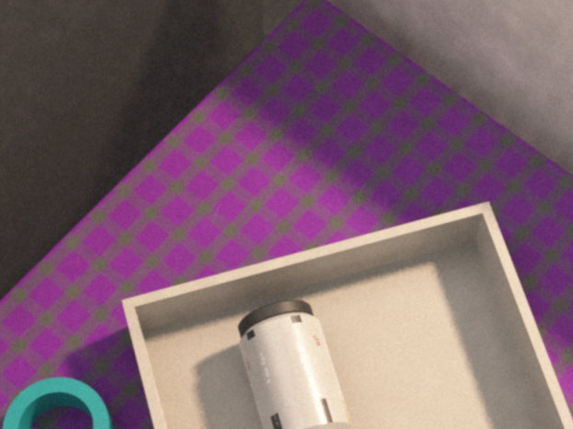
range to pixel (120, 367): 1.5 m
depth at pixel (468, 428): 1.5 m
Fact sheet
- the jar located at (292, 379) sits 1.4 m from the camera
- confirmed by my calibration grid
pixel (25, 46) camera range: 1.4 m
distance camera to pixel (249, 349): 1.4 m
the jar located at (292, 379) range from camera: 1.4 m
